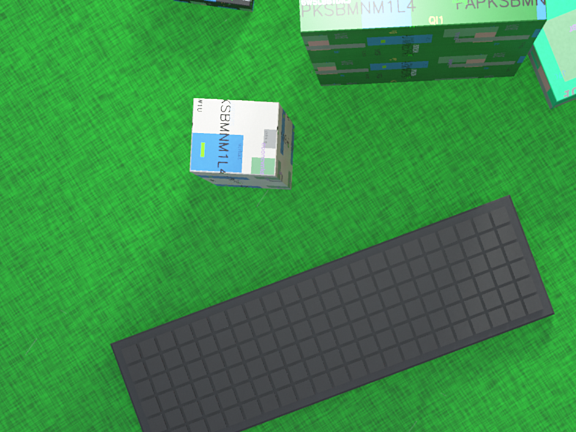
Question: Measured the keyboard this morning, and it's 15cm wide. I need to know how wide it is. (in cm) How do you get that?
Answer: Real size ≈ 15.0 cm (as stated)
There's nothing to calculate: the width is 15.0 cm.
